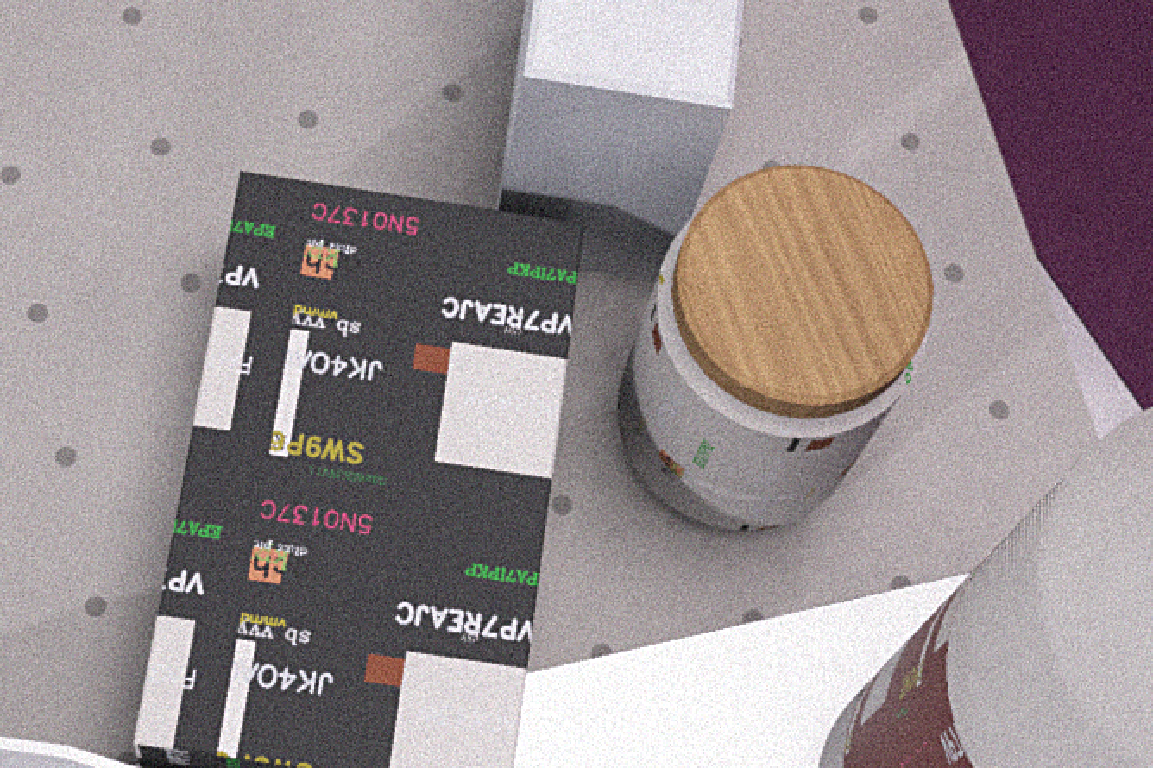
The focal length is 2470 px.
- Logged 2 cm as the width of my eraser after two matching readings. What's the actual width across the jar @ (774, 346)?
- Measured across, the jar @ (774, 346) comes to 7 cm.
